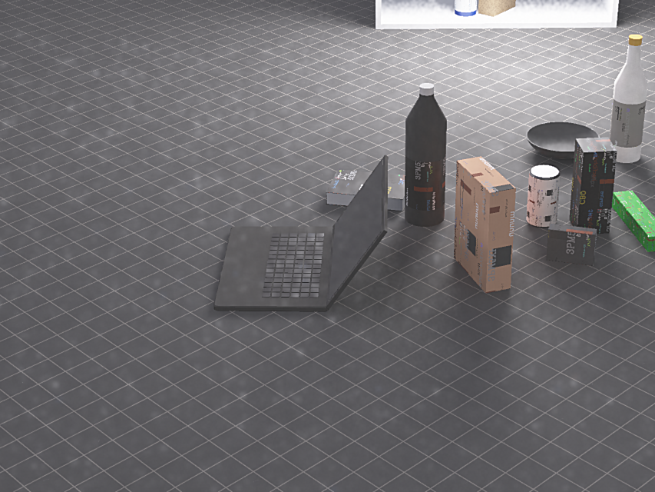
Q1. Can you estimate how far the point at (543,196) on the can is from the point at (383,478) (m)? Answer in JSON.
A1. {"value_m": 0.92}

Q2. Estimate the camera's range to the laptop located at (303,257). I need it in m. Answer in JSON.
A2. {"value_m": 2.77}

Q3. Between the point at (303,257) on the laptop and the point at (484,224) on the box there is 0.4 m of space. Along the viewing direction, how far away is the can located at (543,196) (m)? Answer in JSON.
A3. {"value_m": 2.84}

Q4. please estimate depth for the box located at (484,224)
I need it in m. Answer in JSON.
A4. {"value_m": 2.59}

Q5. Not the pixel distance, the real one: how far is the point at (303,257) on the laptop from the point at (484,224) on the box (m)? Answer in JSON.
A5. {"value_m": 0.4}

